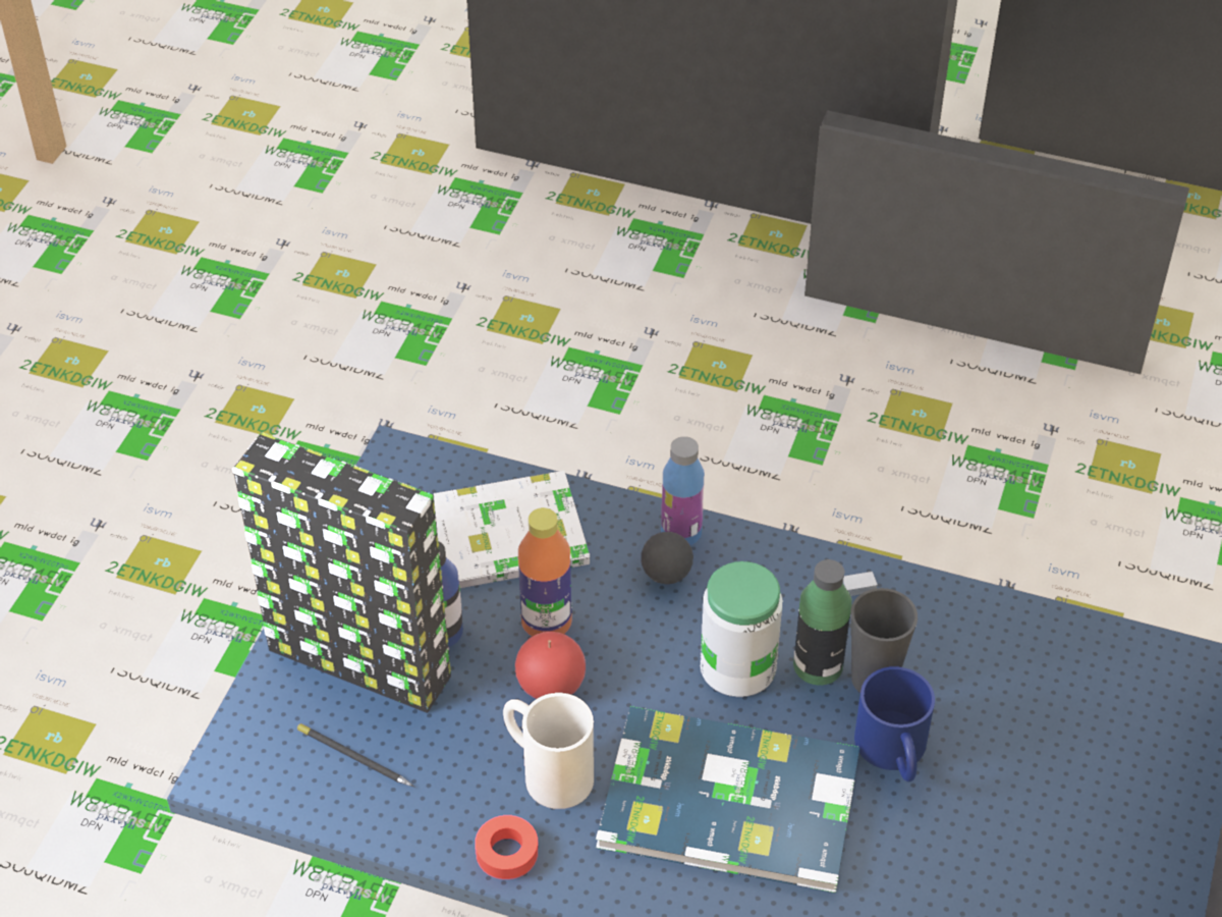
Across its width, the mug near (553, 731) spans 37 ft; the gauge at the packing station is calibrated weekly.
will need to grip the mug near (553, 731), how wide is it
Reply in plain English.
Roughly 0.2 ft. The 37 ft figure must have the wrong number or unit.
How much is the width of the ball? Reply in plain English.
Close to 0.2 ft.
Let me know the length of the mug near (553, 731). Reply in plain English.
Roughly 0.4 ft.
